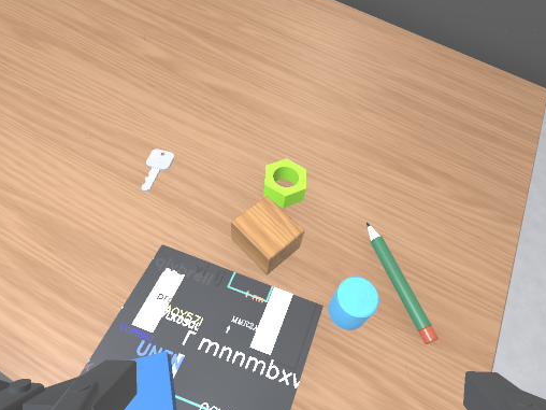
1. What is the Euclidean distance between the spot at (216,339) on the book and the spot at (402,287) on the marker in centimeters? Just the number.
15.7
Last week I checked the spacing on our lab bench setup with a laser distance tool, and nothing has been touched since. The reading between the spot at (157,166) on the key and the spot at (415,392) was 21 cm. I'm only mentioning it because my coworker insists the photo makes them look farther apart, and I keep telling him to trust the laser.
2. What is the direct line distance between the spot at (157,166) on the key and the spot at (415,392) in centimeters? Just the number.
21
